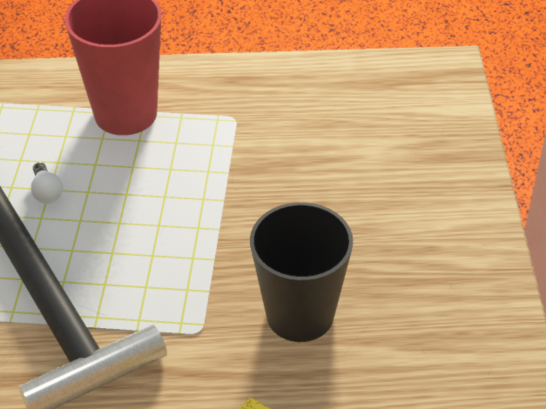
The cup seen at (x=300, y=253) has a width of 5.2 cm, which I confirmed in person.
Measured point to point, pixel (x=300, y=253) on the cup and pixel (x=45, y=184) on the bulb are 17.7 cm apart.
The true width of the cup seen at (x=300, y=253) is 5.2 cm.
